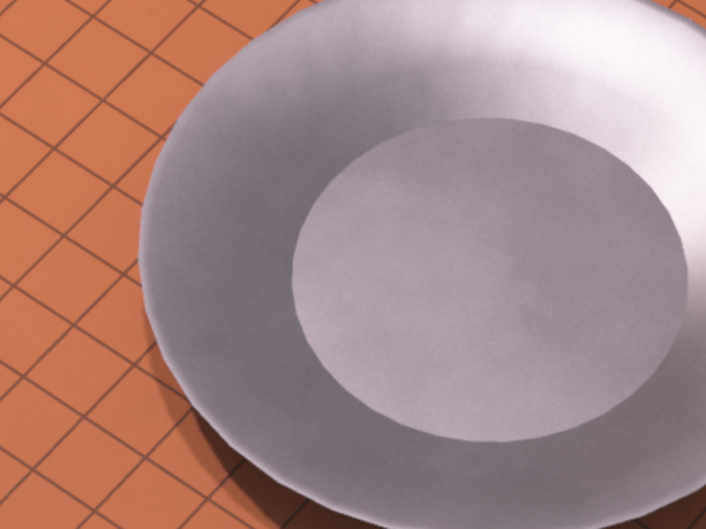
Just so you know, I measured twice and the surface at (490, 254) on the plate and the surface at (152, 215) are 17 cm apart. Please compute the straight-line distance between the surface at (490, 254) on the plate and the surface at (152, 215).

17 cm.

